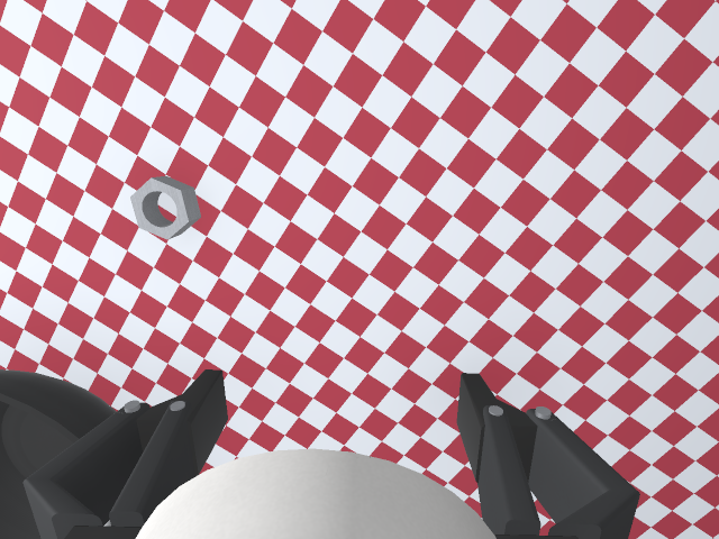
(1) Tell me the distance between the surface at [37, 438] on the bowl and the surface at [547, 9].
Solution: 10.5 in
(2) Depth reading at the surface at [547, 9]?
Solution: 4.9 in
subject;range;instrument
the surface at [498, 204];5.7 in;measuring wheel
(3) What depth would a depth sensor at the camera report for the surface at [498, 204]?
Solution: 5.7 in
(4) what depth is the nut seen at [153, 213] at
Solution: 6 in
